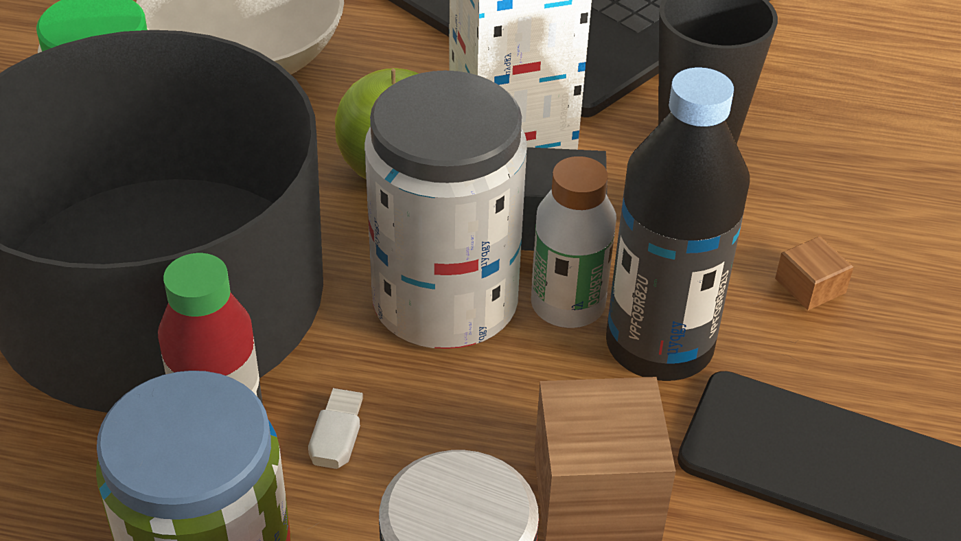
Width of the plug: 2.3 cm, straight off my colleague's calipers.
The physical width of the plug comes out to 2.3 cm.
